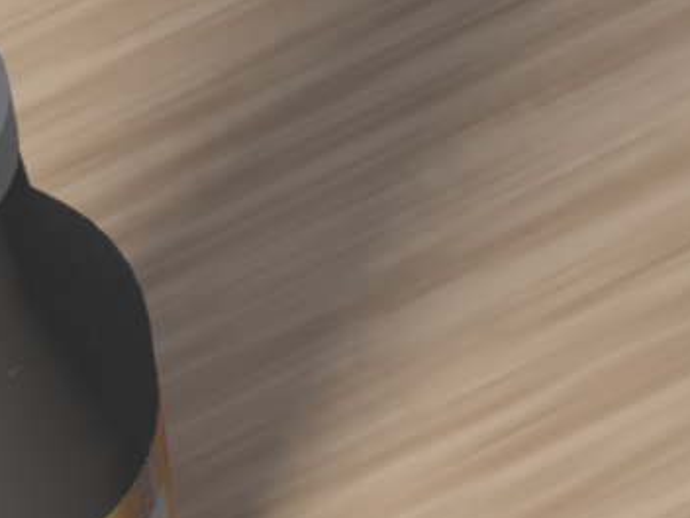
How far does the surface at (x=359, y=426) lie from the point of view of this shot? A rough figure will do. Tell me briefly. Looks like 79 cm.
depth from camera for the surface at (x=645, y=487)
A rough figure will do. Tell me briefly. Maybe 78 cm.
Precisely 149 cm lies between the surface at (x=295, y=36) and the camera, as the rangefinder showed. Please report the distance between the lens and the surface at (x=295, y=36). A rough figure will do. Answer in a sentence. It's 149 cm, as stated.
